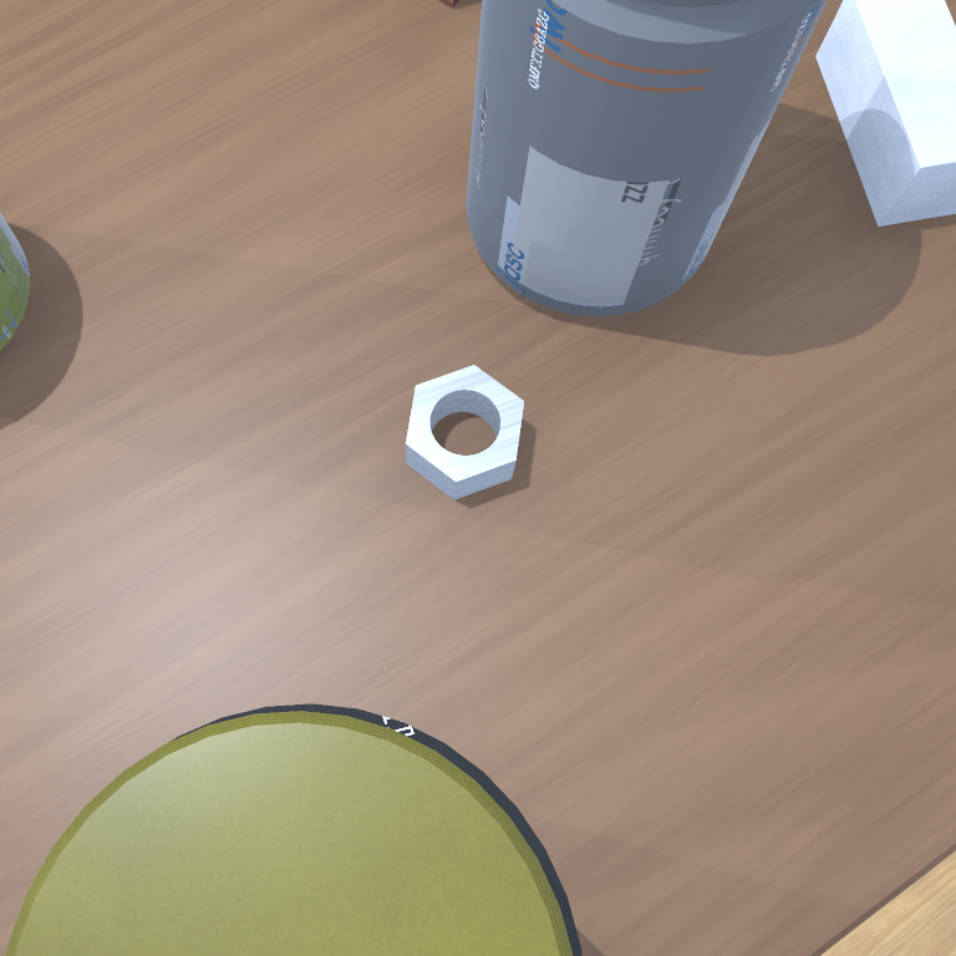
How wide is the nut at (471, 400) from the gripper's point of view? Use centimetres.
3.2
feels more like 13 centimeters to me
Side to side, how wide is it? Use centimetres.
3.2
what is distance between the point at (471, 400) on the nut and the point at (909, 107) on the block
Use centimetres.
15.9
